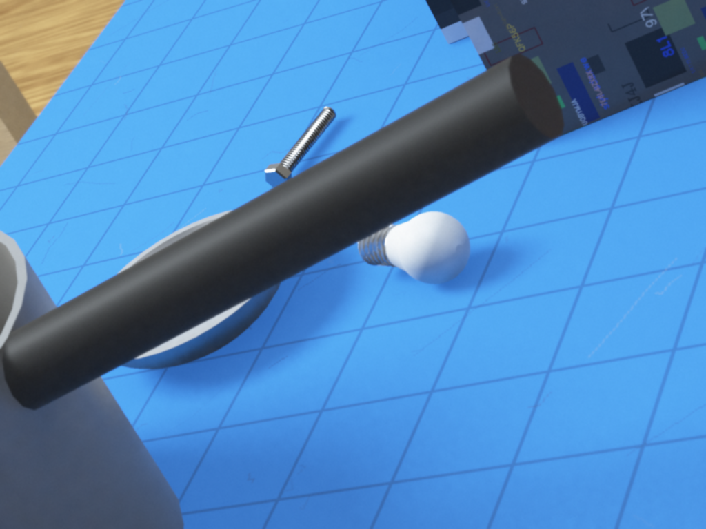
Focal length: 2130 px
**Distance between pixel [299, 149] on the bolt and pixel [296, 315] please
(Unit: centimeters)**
10.7

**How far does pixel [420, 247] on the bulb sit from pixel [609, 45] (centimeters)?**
10

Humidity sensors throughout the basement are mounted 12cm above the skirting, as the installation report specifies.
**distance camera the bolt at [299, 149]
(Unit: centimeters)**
79.8

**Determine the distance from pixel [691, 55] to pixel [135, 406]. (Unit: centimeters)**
21.8

